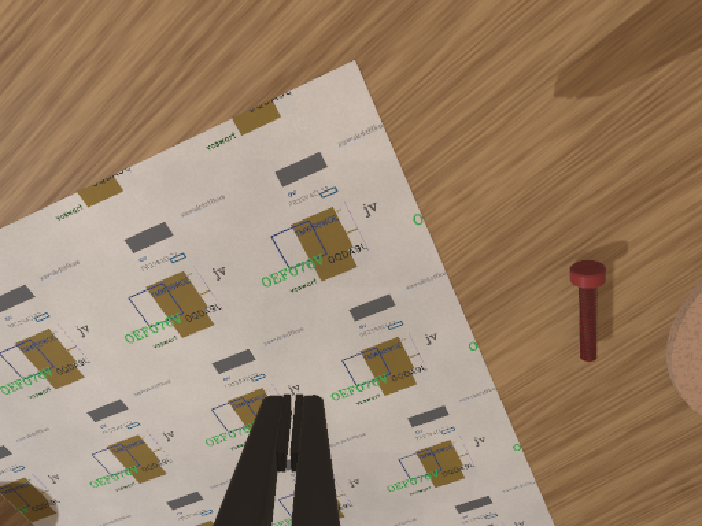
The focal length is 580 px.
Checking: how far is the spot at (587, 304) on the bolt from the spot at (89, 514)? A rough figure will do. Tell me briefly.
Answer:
Somewhere around 22 cm.
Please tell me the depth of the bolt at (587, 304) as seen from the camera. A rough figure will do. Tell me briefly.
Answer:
Roughly 20 cm.
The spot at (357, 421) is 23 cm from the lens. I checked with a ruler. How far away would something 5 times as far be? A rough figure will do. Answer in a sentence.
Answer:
Going by the figure you gave, it's 115 cm.
